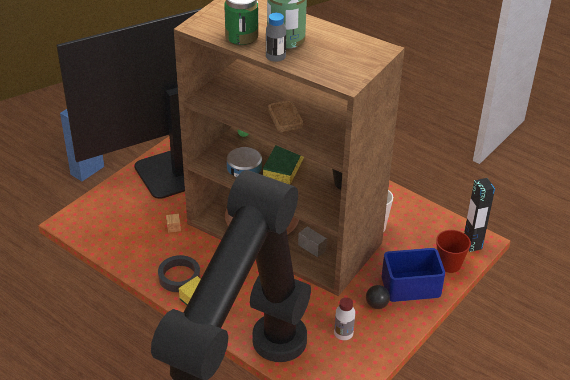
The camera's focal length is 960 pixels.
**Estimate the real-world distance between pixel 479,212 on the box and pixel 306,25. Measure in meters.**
They're about 0.63 m apart.

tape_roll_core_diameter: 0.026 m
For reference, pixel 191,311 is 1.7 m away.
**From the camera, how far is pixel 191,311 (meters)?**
1.7 m, going by the figure you gave.

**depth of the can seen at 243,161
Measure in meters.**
It's 2.32 m away.

